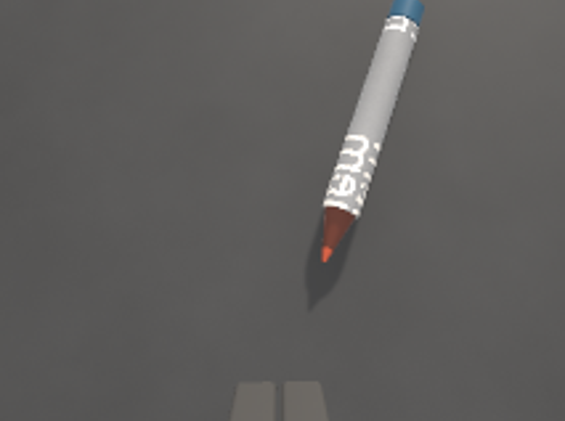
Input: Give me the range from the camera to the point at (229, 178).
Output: The camera is 211 mm from the point at (229, 178).
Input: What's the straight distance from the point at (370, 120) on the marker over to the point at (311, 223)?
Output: Approximately 43 mm.
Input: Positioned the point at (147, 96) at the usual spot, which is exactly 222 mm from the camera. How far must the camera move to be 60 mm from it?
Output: That would be 162 mm.
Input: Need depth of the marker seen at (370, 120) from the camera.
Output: The camera is 200 mm from the marker seen at (370, 120).
